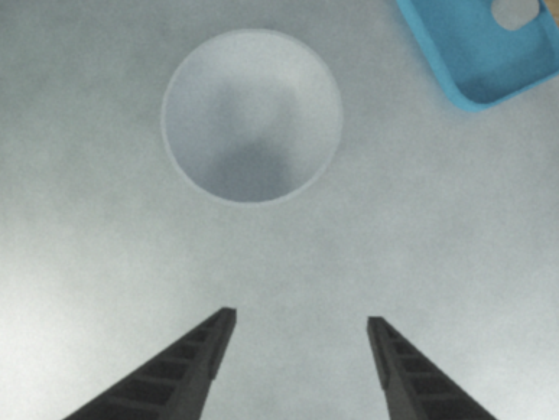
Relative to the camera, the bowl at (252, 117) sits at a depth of 280 millimeters.
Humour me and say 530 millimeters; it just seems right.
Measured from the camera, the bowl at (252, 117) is 280 millimeters away.
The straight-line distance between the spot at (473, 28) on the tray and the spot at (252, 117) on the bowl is 180 millimeters.
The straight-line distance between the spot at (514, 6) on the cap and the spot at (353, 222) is 201 millimeters.
